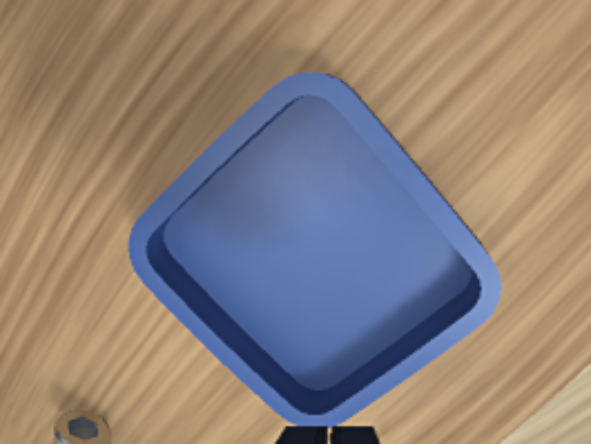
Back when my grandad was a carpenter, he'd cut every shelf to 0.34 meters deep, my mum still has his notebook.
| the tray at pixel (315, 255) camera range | 0.165 meters. |
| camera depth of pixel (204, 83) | 0.158 meters. |
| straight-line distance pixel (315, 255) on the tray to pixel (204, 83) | 0.065 meters. |
